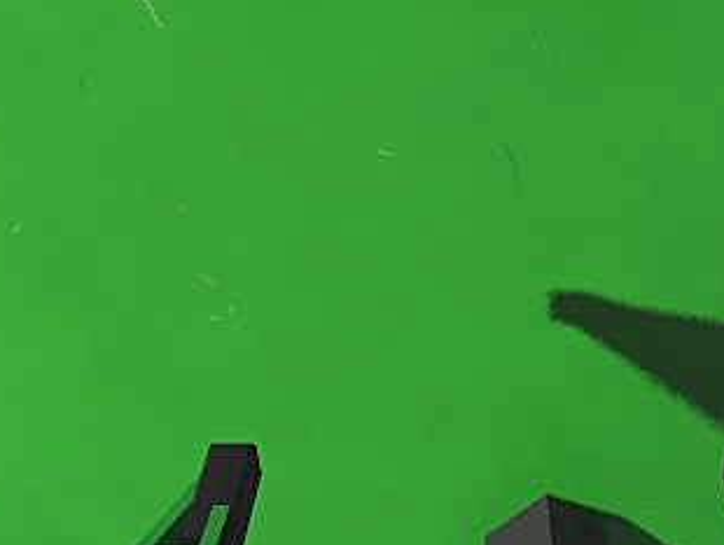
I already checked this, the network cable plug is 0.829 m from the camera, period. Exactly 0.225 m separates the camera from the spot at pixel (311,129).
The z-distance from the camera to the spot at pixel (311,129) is 0.225 m.
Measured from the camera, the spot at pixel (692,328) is 0.251 m away.
